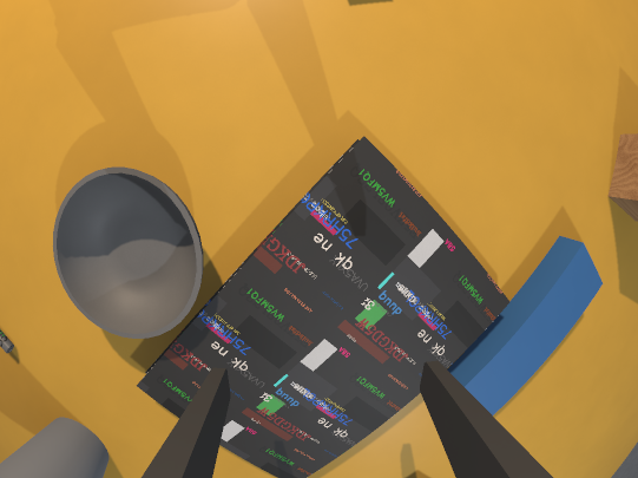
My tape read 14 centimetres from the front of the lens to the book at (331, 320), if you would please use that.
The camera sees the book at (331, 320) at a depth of 14 centimetres.
